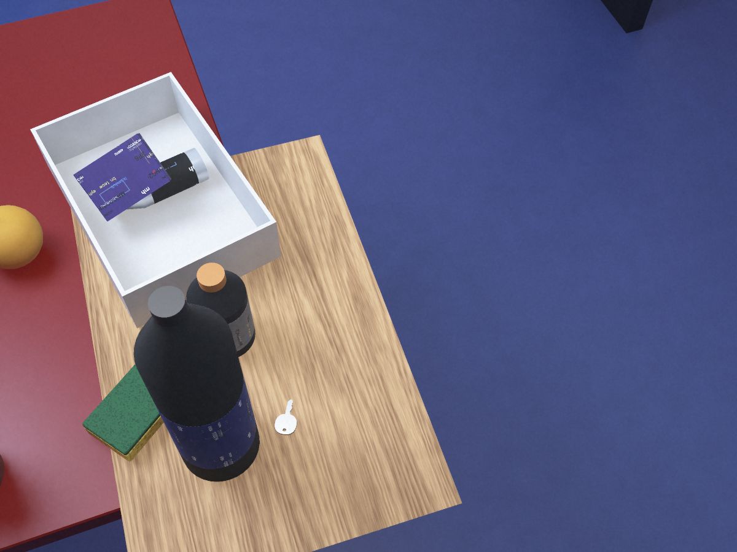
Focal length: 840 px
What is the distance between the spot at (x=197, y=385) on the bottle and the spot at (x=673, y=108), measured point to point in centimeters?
Approximately 203.2 cm
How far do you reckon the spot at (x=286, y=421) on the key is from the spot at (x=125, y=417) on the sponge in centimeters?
Approximately 17.8 cm
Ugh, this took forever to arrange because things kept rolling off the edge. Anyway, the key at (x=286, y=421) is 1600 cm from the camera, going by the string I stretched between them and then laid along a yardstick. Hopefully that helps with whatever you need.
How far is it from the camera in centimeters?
I think there's been a mix-up: it looks like 95.9 cm, not 1600 cm.
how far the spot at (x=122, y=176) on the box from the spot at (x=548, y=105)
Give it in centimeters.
Approximately 161.8 cm
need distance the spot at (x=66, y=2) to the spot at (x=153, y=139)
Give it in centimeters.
Approximately 170.2 cm
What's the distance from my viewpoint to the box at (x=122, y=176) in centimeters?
Approximately 105 cm
